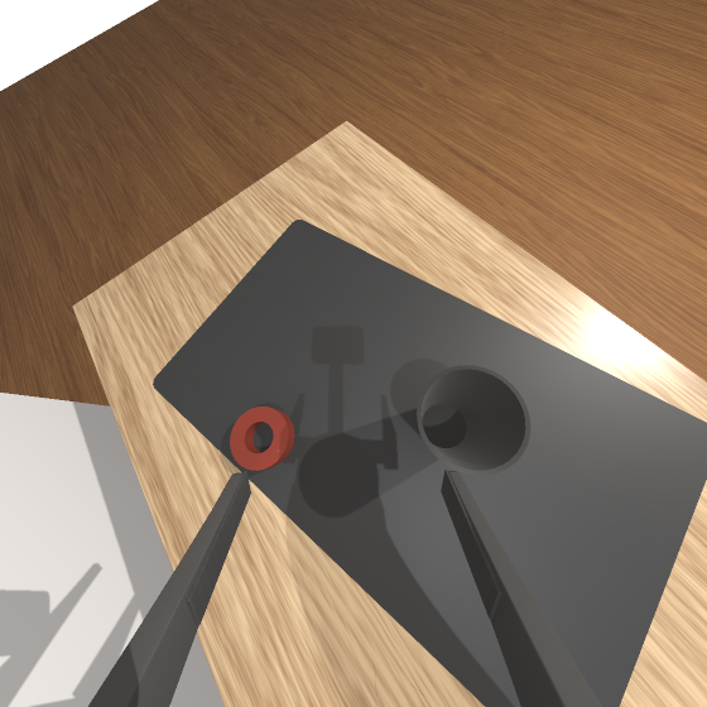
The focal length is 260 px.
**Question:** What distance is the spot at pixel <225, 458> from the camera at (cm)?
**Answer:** 29

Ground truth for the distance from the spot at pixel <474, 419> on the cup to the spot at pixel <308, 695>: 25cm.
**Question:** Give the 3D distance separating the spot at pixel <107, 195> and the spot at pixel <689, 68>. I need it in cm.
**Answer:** 314

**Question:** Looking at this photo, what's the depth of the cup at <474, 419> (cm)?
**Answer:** 23

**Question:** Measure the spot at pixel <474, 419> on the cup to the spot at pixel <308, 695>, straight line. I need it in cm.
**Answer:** 25

